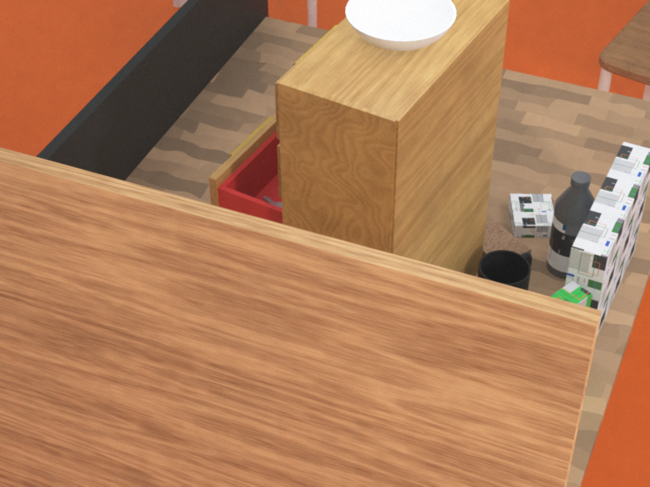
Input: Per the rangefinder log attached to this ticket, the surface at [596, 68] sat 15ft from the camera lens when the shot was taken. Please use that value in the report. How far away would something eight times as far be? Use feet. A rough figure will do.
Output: 120ft
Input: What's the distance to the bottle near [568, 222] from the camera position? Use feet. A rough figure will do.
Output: 8ft
